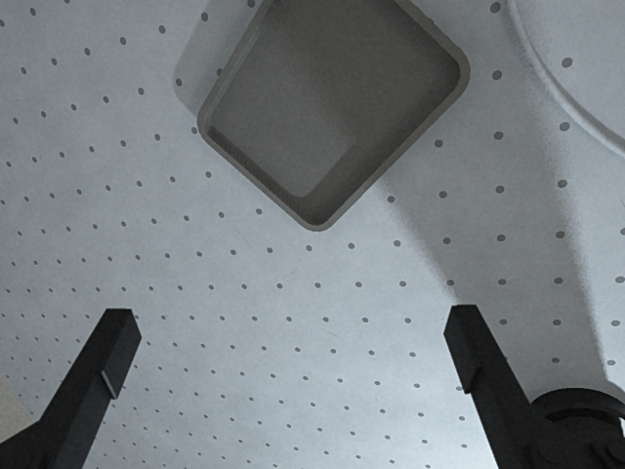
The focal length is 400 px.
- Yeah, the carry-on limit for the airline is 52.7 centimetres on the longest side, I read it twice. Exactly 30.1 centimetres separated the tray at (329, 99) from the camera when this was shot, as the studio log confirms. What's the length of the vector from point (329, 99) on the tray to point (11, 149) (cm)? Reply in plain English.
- I get 35.1 centimetres.
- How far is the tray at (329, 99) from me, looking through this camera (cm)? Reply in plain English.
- 30.1 centimetres.
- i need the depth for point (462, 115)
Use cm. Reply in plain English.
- It's 28.2 centimetres away.
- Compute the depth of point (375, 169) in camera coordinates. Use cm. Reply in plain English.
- 31 centimetres.
